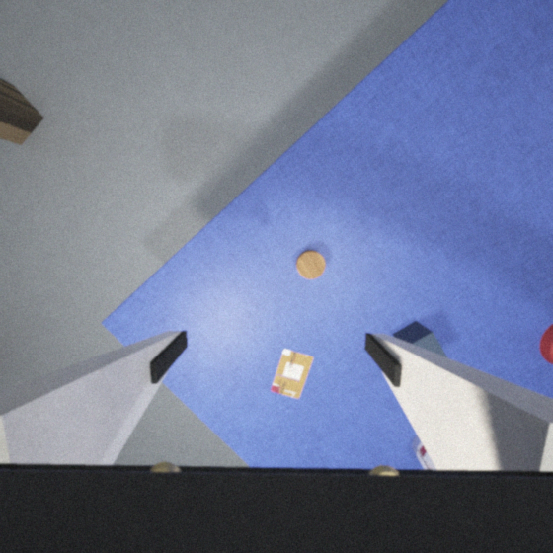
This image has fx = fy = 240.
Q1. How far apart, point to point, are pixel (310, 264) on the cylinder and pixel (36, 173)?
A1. Estimated: 1488 mm.

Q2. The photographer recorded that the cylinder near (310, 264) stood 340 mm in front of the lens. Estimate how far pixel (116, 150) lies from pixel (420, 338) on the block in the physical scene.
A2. It comes to 1297 mm.

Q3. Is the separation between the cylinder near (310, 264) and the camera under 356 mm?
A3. yes

